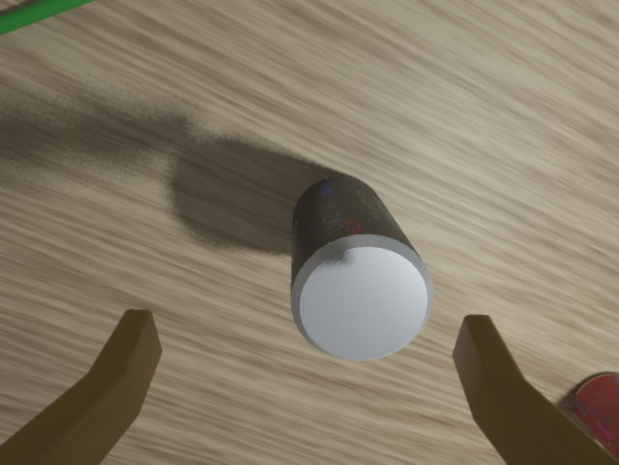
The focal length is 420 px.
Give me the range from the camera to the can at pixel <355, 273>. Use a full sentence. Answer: The camera is separated from the can at pixel <355, 273> by 184 mm.
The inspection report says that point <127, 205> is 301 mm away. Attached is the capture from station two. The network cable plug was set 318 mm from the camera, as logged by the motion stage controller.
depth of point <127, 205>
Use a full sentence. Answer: The camera sees point <127, 205> at a depth of 301 mm.
